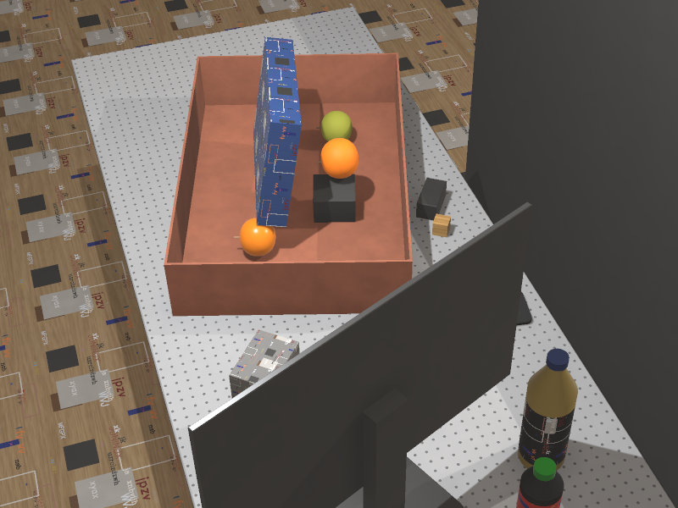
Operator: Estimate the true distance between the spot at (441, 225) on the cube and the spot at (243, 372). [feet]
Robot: 1.9 ft
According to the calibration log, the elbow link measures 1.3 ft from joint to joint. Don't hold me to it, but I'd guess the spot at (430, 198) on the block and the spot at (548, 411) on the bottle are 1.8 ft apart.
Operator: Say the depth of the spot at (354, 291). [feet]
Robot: 6.1 ft
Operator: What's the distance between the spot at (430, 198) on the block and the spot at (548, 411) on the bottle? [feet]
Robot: 2 ft
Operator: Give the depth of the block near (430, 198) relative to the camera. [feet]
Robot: 6.7 ft
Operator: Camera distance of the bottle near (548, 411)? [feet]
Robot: 5.1 ft
